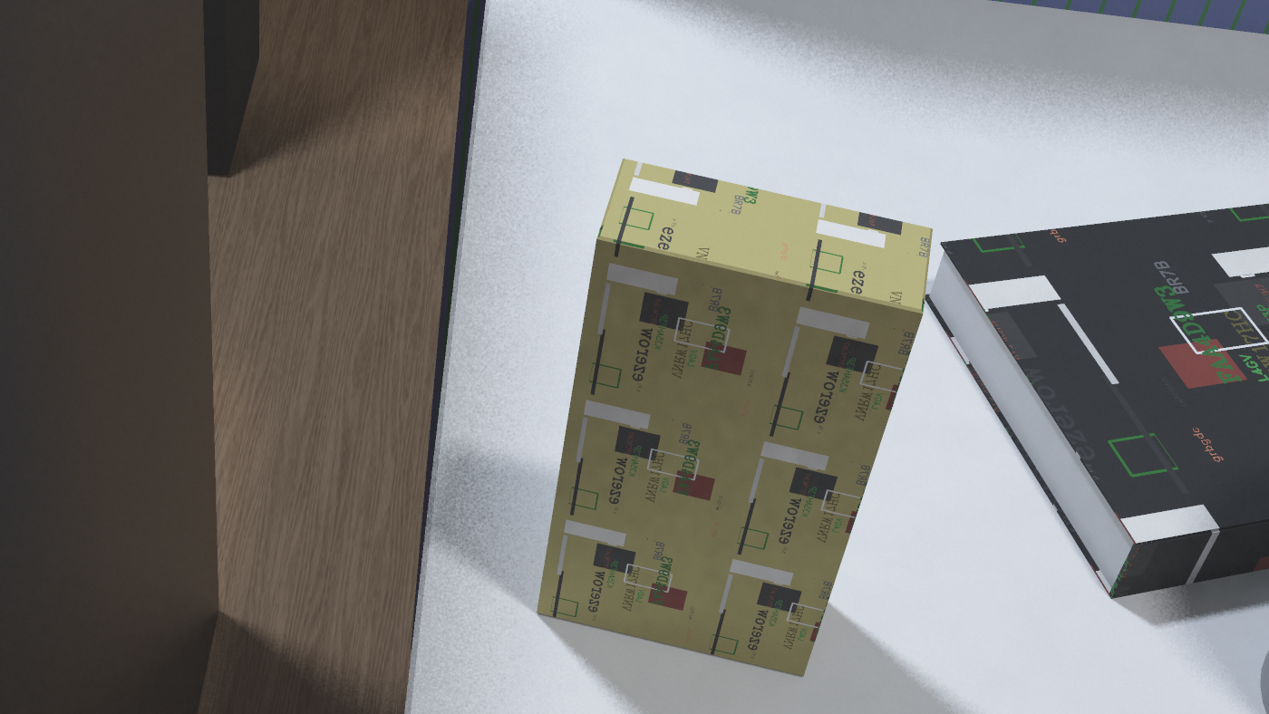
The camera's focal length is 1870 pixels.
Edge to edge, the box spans 9.5 cm.
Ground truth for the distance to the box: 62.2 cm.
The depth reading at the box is 62.2 cm.
